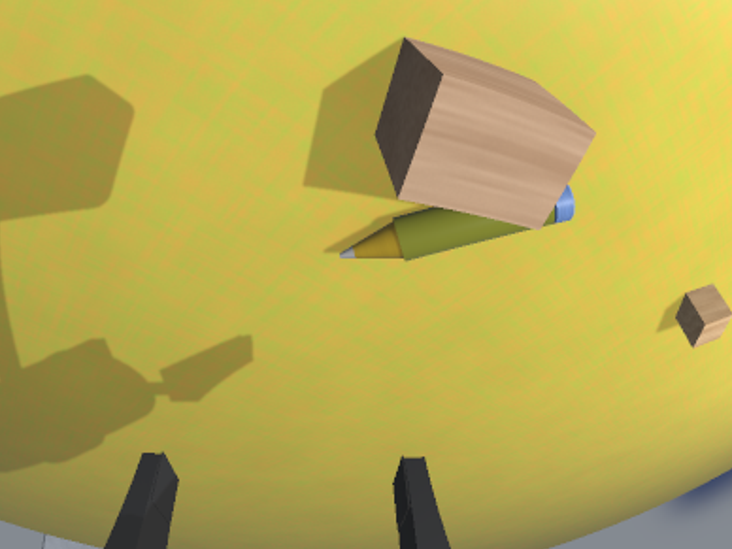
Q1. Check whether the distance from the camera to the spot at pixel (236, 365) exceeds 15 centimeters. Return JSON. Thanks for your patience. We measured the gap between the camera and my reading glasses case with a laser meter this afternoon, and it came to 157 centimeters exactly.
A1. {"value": true}

